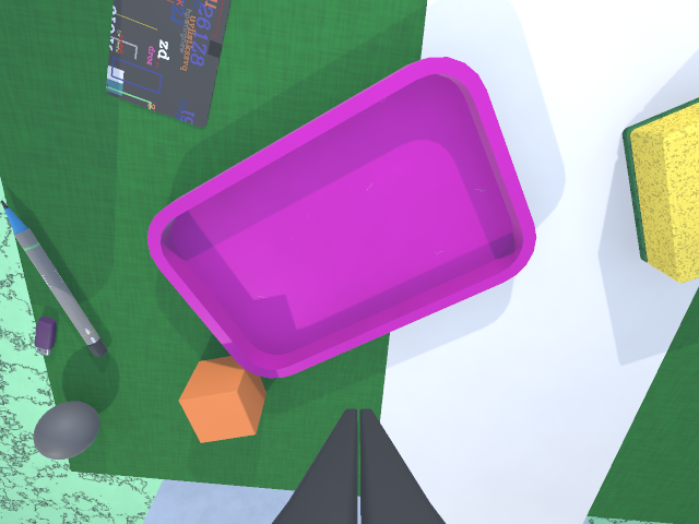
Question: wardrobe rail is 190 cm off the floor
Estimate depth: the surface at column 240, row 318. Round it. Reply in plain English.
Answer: Looks like 27 cm.

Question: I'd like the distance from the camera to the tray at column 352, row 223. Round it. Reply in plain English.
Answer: Around 24 cm.

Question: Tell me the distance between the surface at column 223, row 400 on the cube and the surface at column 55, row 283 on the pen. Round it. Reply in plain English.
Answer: My estimate is 13 cm.

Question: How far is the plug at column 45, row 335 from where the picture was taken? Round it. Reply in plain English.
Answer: Around 27 cm.

